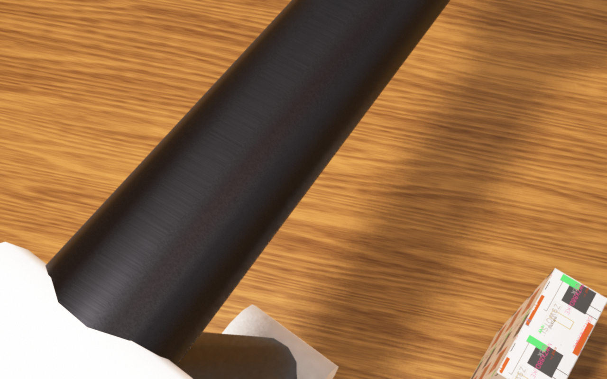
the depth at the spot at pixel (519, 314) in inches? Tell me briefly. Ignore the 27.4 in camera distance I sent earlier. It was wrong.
Seen from the camera, the spot at pixel (519, 314) lies at a depth of 24.8 in.
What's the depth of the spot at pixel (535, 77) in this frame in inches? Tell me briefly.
The camera sees the spot at pixel (535, 77) at a depth of 33.4 in.
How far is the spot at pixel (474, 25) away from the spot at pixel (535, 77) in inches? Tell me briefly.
Straight-line distance, the spot at pixel (474, 25) to the spot at pixel (535, 77): 3.4 in.
